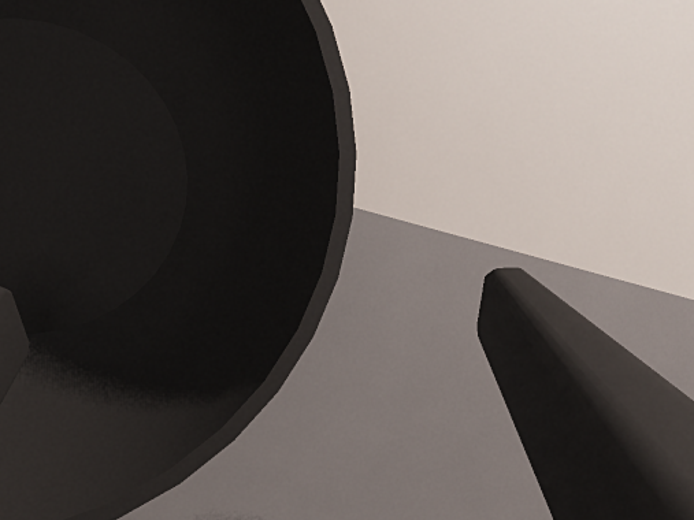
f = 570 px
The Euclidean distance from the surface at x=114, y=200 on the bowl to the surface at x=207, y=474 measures 6.6 centimetres.
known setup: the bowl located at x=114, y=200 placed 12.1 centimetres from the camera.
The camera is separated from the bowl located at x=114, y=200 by 12.1 centimetres.
